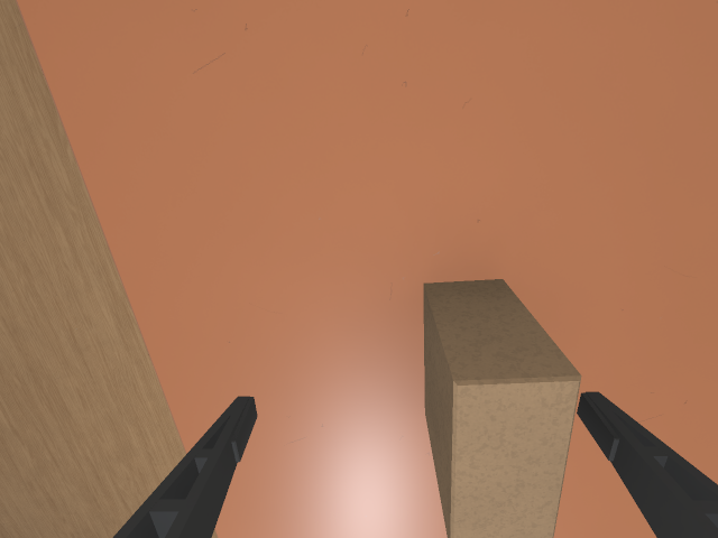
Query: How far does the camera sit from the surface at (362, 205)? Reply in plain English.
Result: Roughly 13.1 cm.
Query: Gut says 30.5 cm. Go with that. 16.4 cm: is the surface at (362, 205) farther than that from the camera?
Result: no
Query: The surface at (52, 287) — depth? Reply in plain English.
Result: Approximately 102.2 cm.
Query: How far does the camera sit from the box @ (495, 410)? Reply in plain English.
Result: Somewhere near 9 cm.
